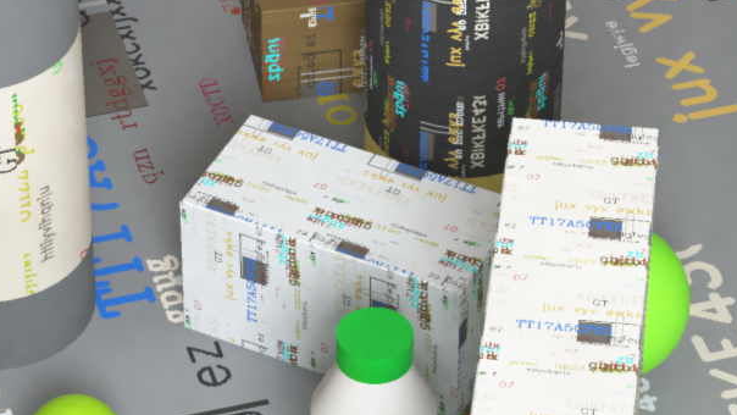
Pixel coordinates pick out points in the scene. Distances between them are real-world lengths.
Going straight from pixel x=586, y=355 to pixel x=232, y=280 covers 0.29 meters.
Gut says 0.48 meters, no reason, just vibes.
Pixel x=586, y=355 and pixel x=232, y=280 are 0.29 meters apart.
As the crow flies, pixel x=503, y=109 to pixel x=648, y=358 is 0.13 meters.
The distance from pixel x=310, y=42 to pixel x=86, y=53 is 0.12 meters.
